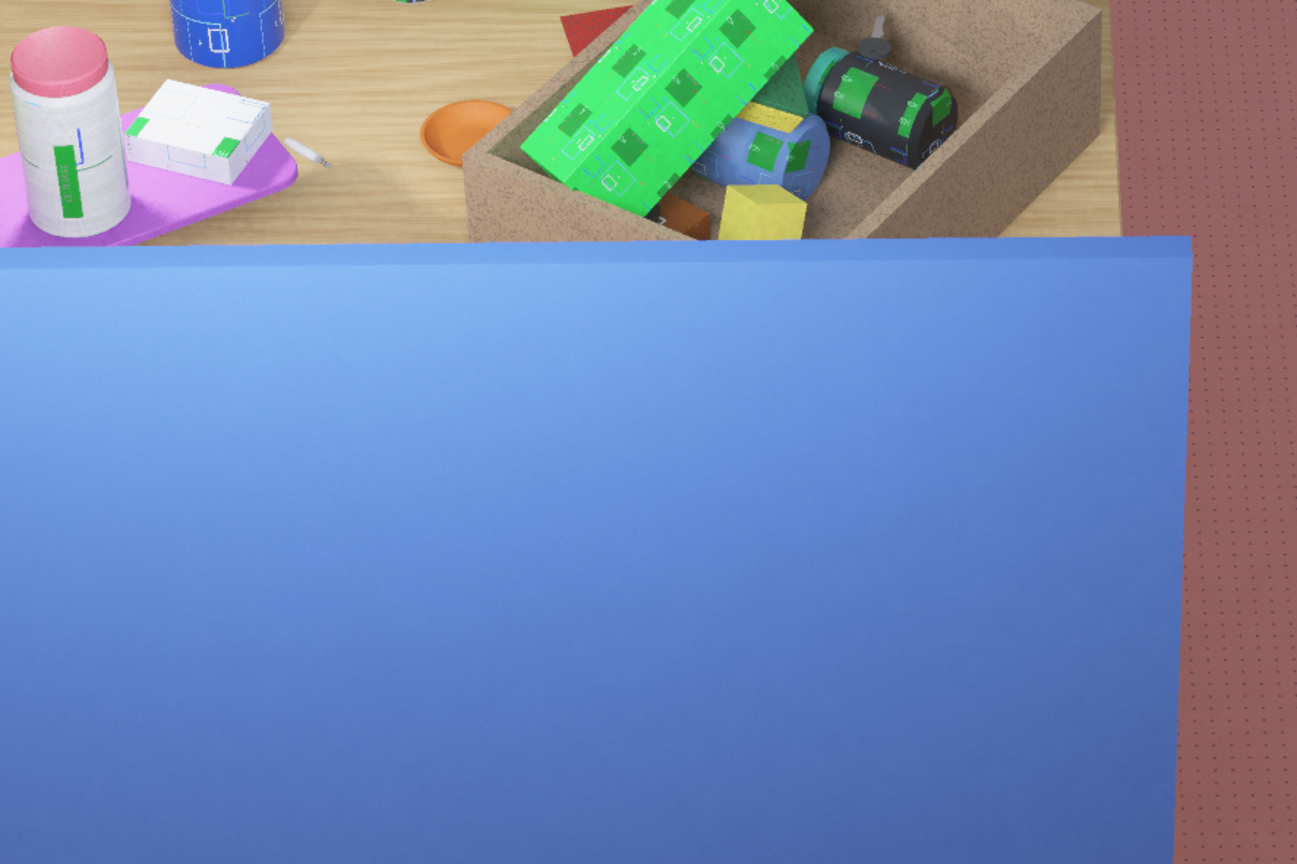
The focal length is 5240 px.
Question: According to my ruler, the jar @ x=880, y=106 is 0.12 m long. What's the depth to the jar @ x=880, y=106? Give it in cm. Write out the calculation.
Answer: True span = 12.0 cm (as stated)
Edges: (805, 78), (949, 135)
Apparent span = √((949 - 805)² + (135 - 78)²) = 155 px
Depth = focal length × true span / apparent span = 5240 × 12.0 / 155 = 405.7 cm
